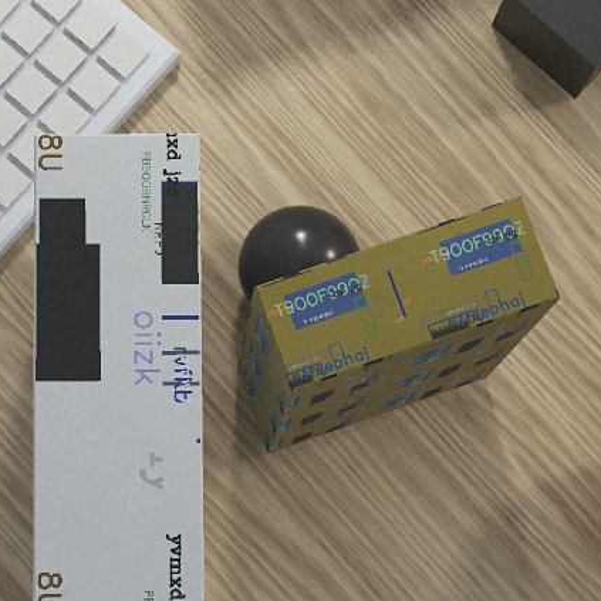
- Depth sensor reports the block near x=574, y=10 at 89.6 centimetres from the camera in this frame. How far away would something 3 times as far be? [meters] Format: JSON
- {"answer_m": 2.688}
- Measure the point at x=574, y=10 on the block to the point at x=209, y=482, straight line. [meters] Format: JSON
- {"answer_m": 0.24}
